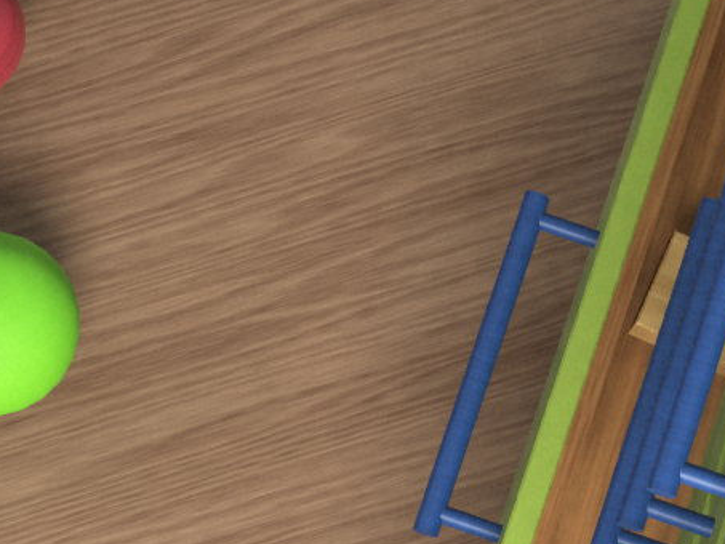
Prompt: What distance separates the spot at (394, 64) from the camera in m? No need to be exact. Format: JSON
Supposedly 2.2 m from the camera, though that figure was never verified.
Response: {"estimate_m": 1.9}

